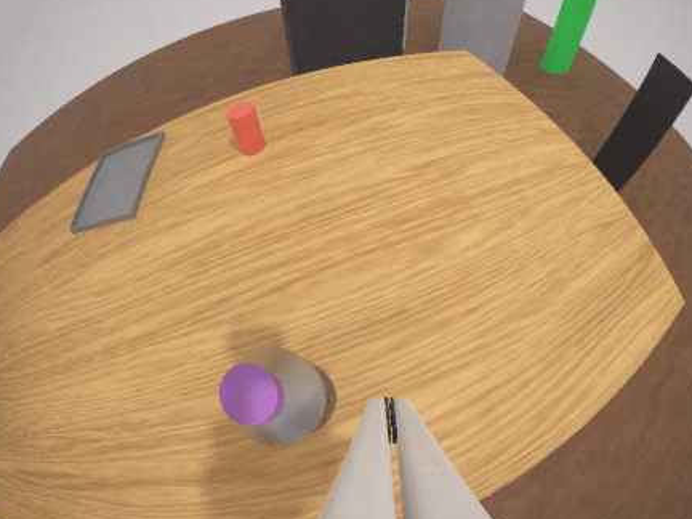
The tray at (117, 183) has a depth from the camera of 37.4 cm.
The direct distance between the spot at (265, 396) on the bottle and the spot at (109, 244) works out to 36.2 cm.
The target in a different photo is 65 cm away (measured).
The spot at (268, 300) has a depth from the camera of 28 cm.
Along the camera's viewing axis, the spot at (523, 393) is 22.1 cm out.
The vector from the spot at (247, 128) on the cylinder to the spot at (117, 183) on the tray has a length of 25.4 cm.
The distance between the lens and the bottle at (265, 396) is 12.5 cm.
